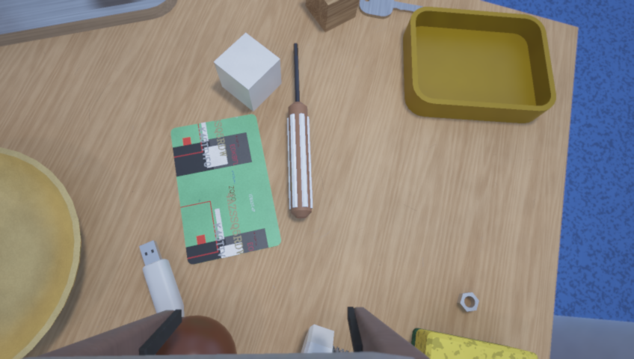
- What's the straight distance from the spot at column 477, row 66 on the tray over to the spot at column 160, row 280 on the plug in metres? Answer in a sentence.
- It comes to 0.242 meters.
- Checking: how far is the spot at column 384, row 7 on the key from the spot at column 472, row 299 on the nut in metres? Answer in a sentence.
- It's about 0.204 meters.
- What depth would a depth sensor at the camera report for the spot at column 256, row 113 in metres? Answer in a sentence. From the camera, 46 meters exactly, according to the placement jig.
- That 46 meters doesn't fit this picture. I'd estimate 0.241 meters.
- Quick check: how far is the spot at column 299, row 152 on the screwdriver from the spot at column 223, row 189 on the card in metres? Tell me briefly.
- Approximately 0.051 meters.
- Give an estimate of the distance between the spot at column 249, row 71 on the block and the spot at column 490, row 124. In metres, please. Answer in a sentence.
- That's roughly 0.16 meters.
